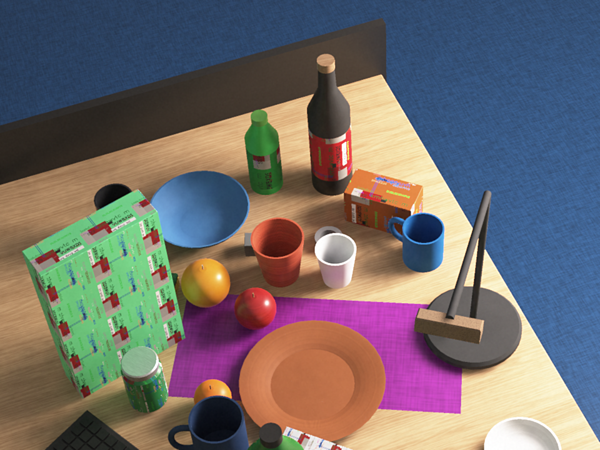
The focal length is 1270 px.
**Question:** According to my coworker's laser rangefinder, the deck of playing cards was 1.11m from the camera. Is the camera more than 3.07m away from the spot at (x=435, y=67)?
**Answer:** yes

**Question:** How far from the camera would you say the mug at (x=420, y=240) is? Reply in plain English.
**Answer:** It's roughly 2.25m from the lens.

